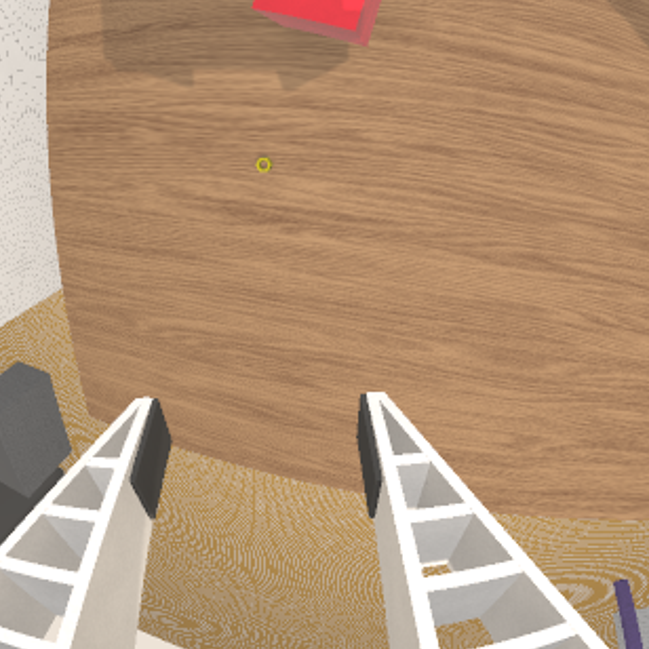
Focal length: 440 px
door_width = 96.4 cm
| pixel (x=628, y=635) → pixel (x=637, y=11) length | 256 cm. |
